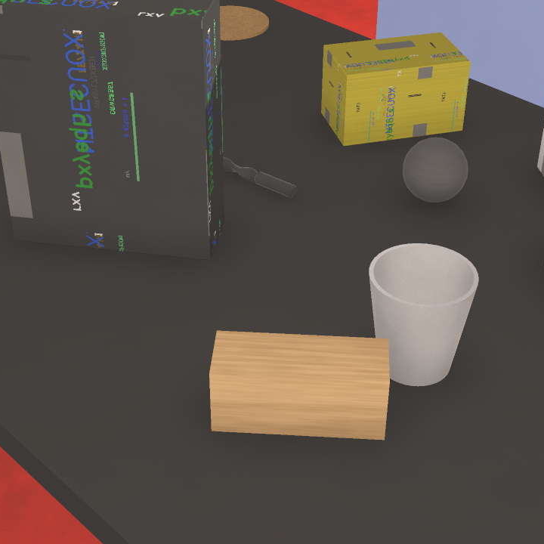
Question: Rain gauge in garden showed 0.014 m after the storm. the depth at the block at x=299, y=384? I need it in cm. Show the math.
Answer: Physical span ≈ 6.6 cm
Edges: (296, 435), (301, 335)
Span in the image = √((301 − 296)² + (435 − 335)²) = 100 px
Focal length ≈ 1080 px
Distance = focal length × physical span / span in the image = 1080 × 6.6 / 100 = 71.3 cm
